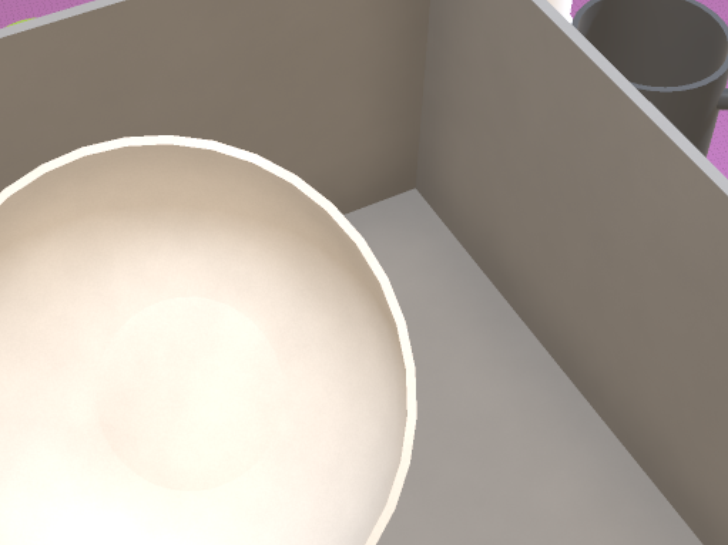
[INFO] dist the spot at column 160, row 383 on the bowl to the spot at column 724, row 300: 20 cm
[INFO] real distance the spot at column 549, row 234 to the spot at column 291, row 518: 20 cm
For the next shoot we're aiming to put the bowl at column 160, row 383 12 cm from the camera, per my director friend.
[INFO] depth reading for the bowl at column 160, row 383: 53 cm
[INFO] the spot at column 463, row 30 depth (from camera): 65 cm
